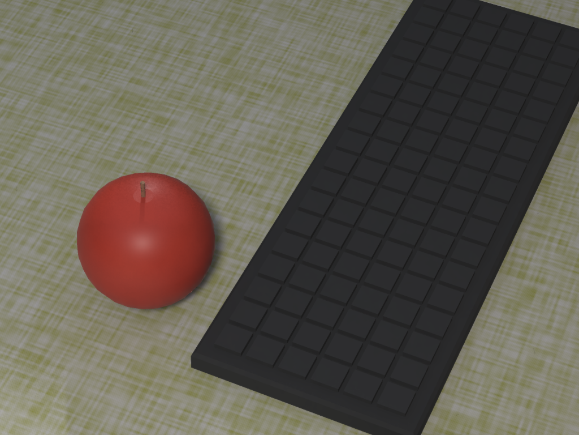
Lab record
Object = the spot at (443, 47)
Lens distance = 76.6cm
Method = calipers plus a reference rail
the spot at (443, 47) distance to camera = 76.6cm
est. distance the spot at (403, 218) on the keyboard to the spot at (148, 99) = 14.6cm
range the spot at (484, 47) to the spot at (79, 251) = 23.9cm
